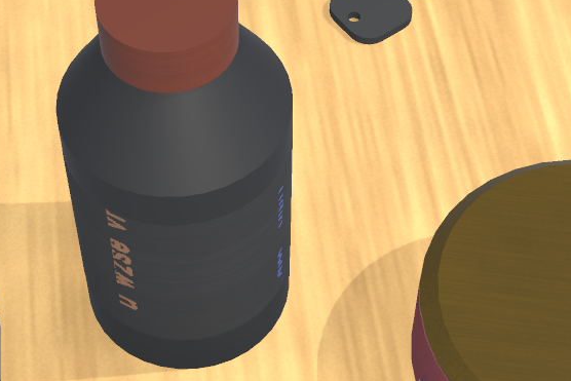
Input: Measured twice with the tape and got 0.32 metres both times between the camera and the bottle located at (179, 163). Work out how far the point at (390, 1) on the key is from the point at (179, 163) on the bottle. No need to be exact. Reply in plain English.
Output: I get 0.16 metres.
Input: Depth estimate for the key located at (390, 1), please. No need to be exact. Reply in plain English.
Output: It's 0.46 metres away.
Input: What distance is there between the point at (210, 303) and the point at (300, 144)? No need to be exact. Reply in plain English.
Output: It comes to 0.08 metres.
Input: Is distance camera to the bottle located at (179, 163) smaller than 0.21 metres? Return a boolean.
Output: false
